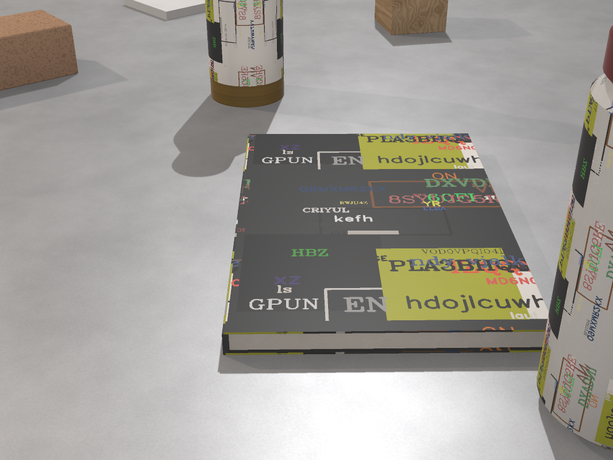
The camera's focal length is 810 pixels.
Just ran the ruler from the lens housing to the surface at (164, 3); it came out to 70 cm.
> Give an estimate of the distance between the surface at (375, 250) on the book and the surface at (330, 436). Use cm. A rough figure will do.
Measured in 3D, the distance from the surface at (375, 250) on the book to the surface at (330, 436) is 10 cm.
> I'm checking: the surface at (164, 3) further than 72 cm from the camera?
nope
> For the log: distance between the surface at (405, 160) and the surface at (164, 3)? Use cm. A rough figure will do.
The straight-line distance between the surface at (405, 160) and the surface at (164, 3) is 36 cm.
